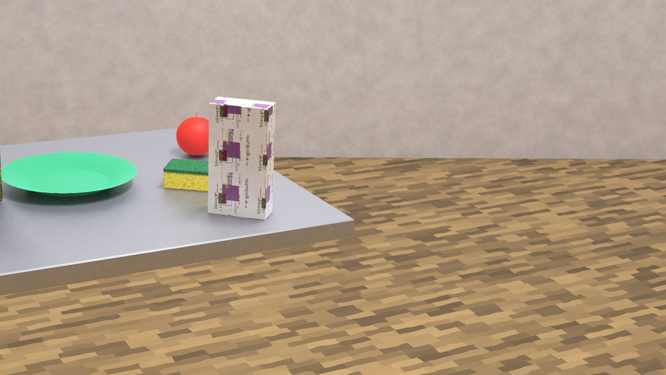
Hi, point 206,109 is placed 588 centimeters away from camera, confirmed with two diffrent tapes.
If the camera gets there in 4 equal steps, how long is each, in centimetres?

147 centimeters

